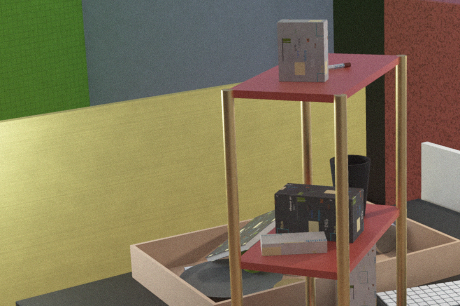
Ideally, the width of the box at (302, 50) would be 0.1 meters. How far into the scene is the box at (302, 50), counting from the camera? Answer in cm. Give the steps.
Physical size ≈ 7.5 cm
Opposite edges: (278, 51), (327, 50)
Size in pixels = √((327 - 278)² + (51 - 50)²) = 49 px
Focal length ≈ 1050 px
Distance = focal length × physical size / size in pixels = 1050 × 7.5 / 49 = 160.7 cm
